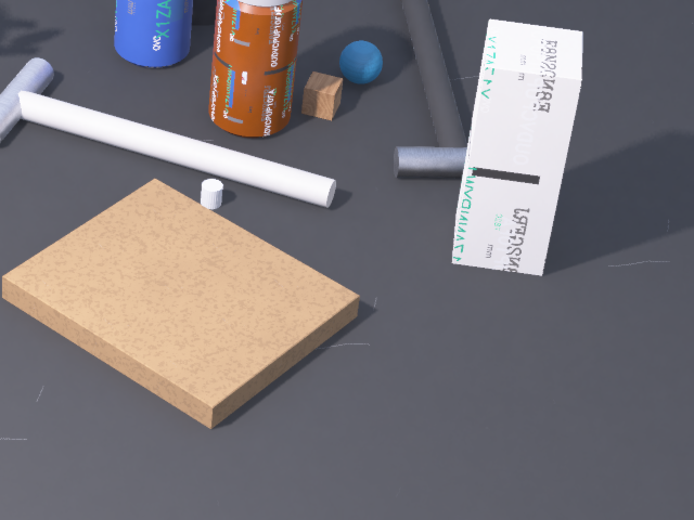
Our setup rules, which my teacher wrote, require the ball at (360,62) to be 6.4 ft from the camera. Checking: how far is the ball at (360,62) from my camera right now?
6.6 ft
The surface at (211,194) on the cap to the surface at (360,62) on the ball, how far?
0.8 ft
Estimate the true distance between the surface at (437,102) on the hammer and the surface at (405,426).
1.3 ft
